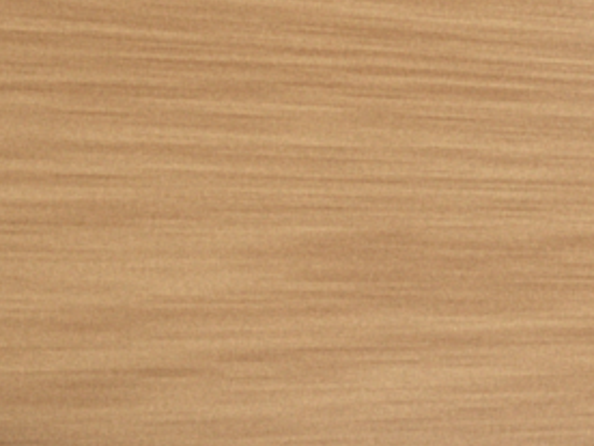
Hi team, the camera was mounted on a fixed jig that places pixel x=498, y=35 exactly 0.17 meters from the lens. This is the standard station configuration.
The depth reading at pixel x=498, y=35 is 0.17 meters.
